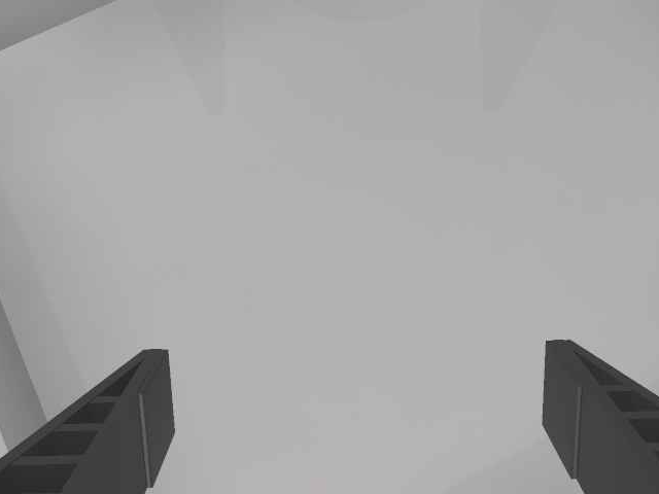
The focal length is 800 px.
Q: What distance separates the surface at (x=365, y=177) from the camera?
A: Maybe 232 millimeters.
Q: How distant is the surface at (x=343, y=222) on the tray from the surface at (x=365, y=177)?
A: Close to 15 millimeters.
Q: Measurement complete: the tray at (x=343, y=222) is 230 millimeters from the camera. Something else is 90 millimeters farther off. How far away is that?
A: That comes to 320 millimeters.
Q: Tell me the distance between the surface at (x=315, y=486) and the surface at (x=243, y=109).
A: 110 millimeters
